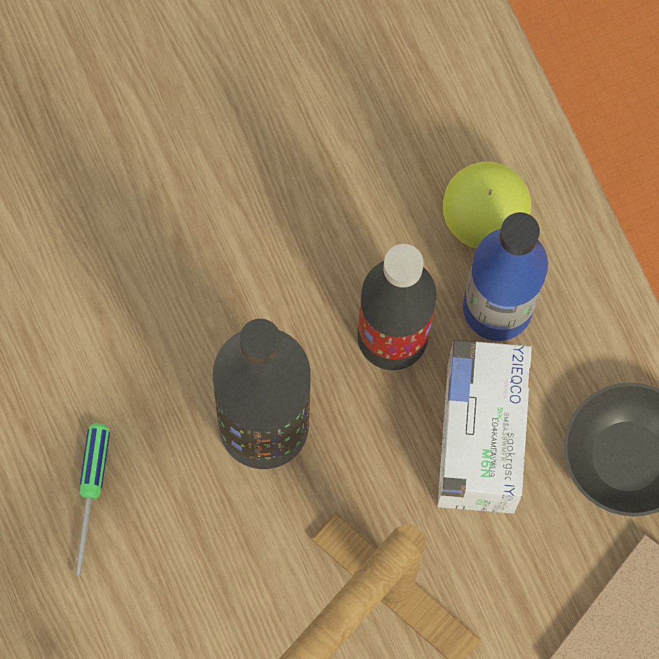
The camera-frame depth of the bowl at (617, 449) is 2.28 meters.
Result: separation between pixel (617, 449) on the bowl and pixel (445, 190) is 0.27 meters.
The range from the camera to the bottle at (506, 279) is 2.17 meters.
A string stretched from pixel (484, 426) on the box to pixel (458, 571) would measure 0.13 meters.
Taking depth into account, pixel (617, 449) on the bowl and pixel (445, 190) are 0.27 meters apart.
